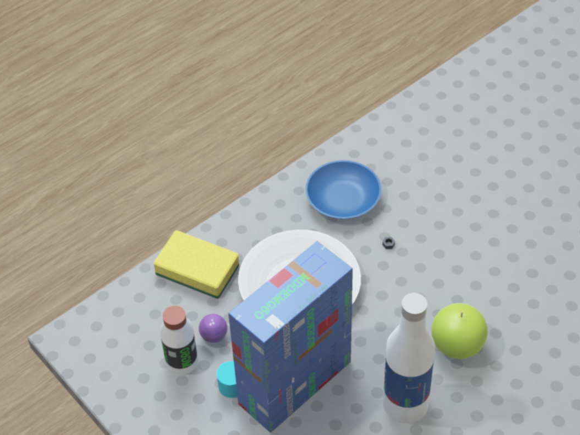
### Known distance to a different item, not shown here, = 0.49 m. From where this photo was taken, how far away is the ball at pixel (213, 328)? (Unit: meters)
1.76 m

